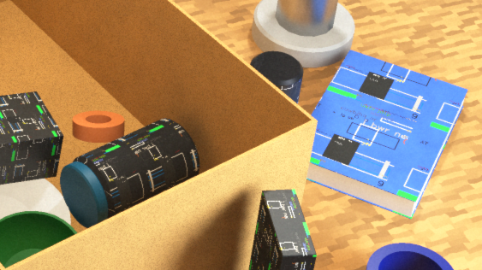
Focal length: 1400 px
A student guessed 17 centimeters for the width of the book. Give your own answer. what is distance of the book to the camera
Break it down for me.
Actual span ≈ 16.5 cm
Opposite edges: (316, 107), (440, 154)
Span in pixels = √((440 - 316)² + (154 - 107)²) = 133 px
Depth = focal length · actual span / span in pixels = 1400 · 16.5 / 133 = 173.7 cm
